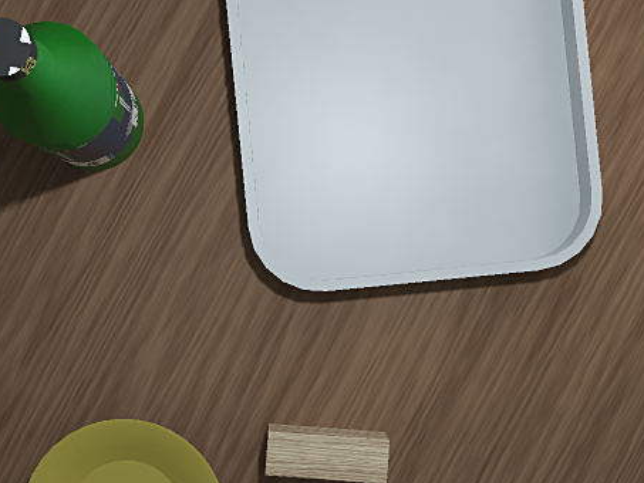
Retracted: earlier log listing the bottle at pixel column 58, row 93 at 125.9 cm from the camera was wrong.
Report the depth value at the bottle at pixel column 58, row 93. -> Roughly 64.9 cm
